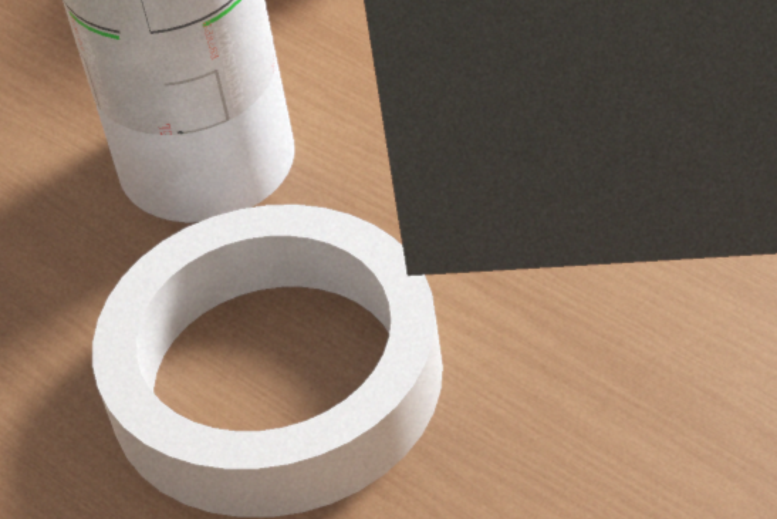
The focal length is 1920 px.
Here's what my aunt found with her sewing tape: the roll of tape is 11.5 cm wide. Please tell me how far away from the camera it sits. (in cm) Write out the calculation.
True size = 11.5 cm (given)
Endpoints: (99, 387), (436, 335)
Apparent size = √((436 − 99)² + (387 − 335)²) = 341 px
Distance from the camera = focal length × true size ÷ apparent size = 1920 × 11.5 ÷ 341 = 64.8 cm
